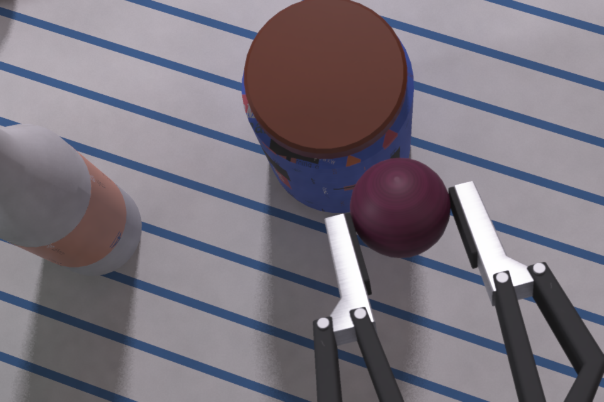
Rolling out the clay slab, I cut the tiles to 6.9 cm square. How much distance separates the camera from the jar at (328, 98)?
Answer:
The camera is 52.9 cm from the jar at (328, 98).
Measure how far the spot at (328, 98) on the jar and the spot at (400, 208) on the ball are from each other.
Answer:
10.9 cm or so.
